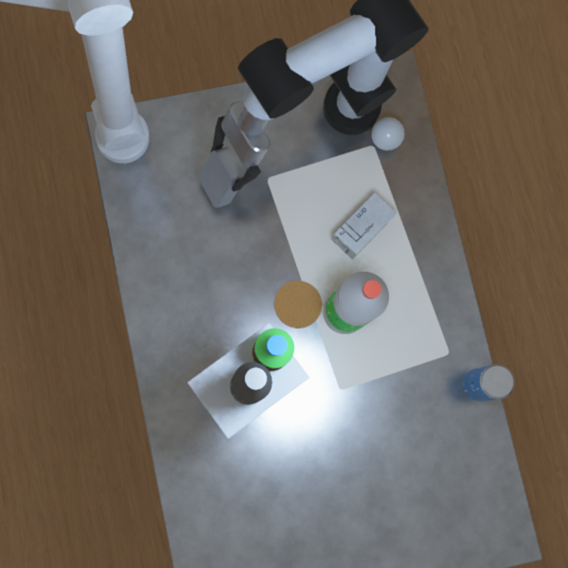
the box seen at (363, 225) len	0.13 m
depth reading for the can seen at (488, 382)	1.73 m
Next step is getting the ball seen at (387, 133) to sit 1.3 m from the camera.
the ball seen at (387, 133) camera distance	1.86 m
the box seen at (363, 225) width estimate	0.06 m
